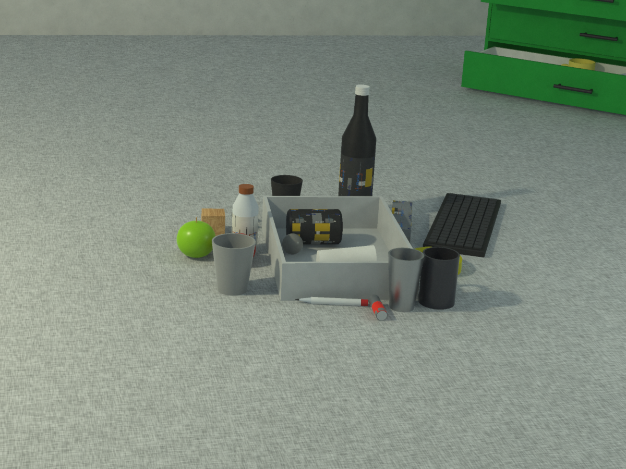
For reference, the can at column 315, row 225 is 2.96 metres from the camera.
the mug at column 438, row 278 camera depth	2.64 metres
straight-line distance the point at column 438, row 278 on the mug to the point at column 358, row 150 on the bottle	0.62 metres
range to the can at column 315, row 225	2.96 metres
